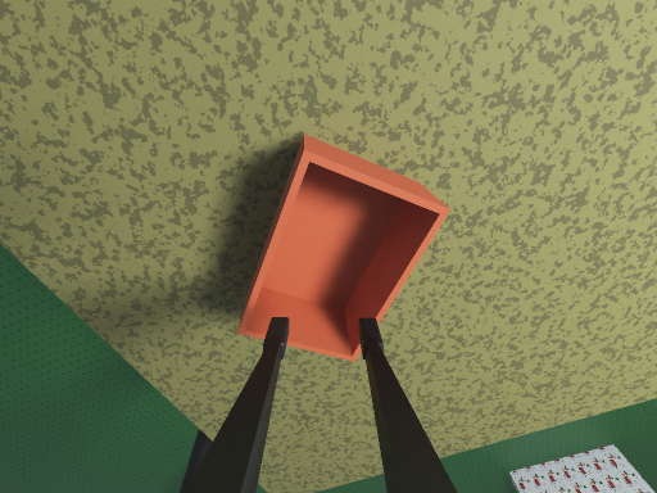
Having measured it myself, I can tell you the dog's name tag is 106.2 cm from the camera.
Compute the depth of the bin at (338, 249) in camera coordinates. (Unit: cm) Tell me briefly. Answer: The scene depth at the bin at (338, 249) is 26.6 cm.
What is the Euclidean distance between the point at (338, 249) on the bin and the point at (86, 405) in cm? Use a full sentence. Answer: From the point at (338, 249) on the bin to the point at (86, 405) it is 167 cm.
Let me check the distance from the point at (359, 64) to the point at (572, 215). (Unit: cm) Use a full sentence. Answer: The vector from the point at (359, 64) to the point at (572, 215) has a length of 23 cm.
